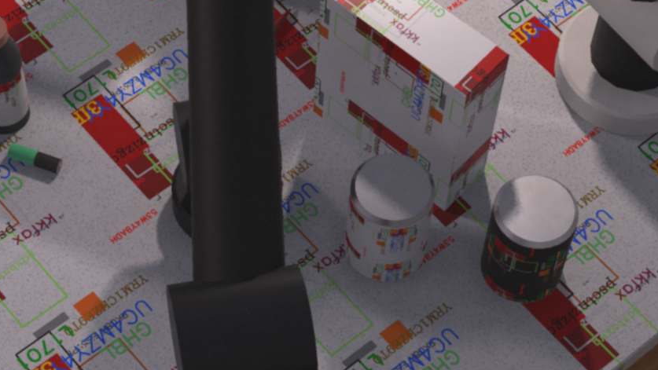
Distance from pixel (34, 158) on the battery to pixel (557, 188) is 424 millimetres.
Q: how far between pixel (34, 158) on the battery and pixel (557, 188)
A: I get 424 millimetres.
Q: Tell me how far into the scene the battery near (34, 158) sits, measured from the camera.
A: The depth is 1555 millimetres.
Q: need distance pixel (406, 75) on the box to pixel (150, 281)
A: Straight line: 263 millimetres.
